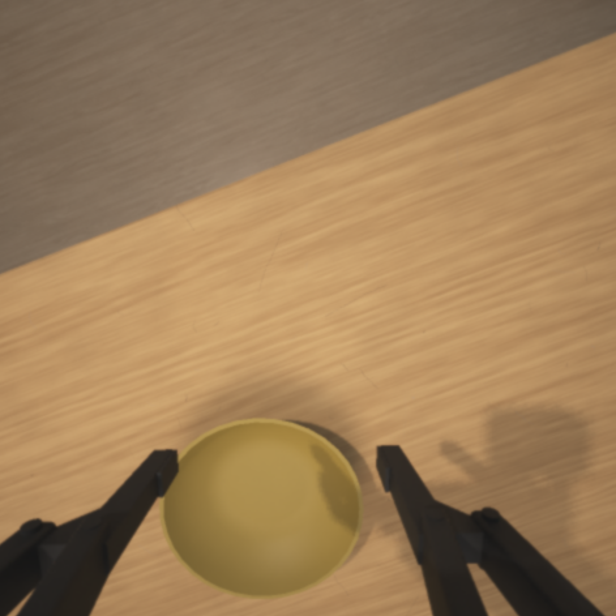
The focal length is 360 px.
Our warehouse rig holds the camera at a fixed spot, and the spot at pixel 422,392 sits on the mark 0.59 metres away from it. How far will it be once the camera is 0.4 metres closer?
0.19 metres.
